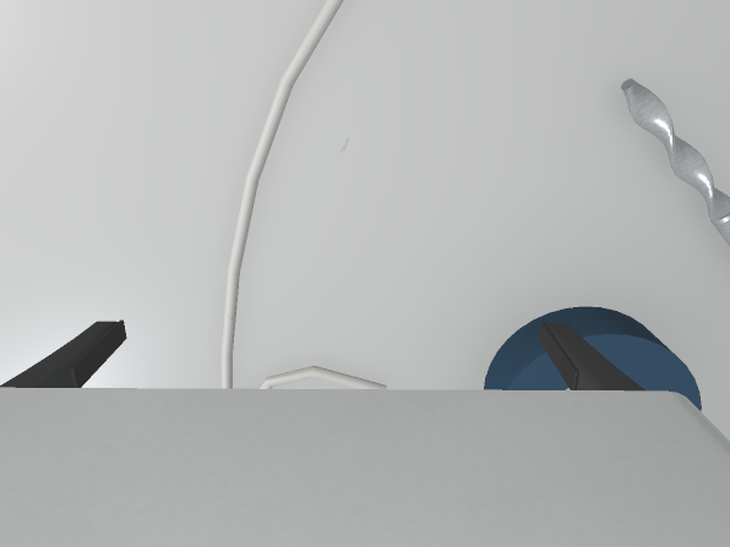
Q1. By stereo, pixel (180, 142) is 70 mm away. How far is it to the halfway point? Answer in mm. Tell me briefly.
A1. That comes to 35 mm.

